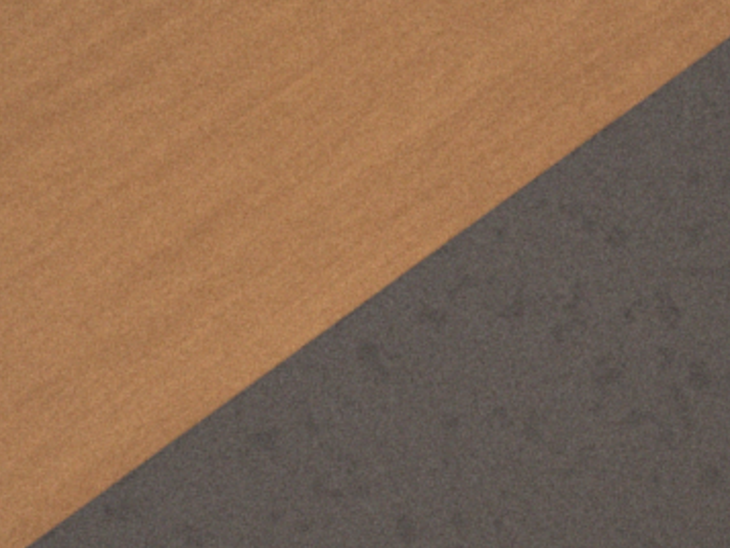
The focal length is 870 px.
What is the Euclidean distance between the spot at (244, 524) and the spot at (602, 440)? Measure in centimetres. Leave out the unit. 7.5
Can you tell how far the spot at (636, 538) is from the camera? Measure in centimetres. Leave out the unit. 16.8
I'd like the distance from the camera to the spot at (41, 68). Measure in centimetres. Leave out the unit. 158.2
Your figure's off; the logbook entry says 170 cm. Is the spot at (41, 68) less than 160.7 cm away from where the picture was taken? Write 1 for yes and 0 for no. 0
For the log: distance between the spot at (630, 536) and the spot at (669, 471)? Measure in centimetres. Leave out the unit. 1.6
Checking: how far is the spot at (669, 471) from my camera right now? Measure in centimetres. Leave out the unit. 18.5
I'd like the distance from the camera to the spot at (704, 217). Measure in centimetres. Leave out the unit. 20.6
